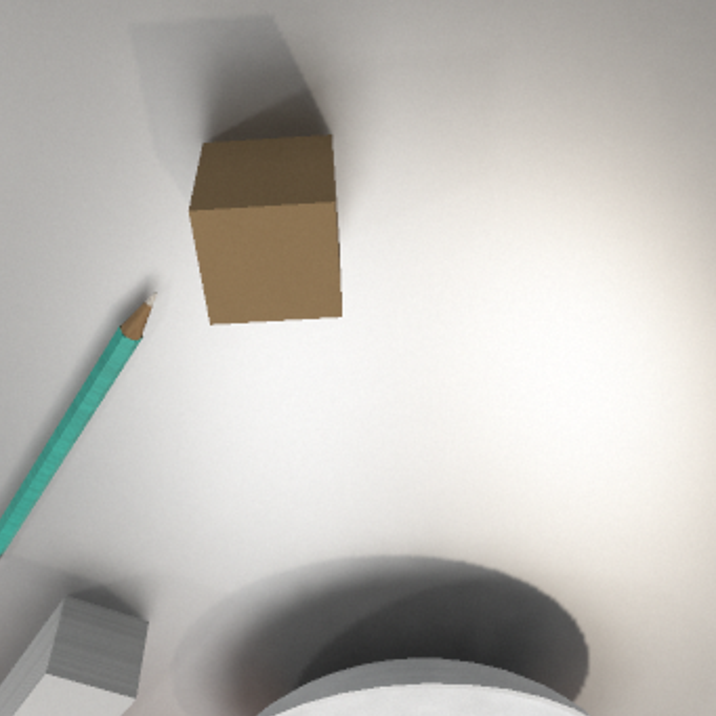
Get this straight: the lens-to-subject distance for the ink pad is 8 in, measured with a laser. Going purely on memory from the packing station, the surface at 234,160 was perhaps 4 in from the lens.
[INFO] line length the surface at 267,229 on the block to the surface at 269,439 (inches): 4
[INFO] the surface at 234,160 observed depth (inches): 8
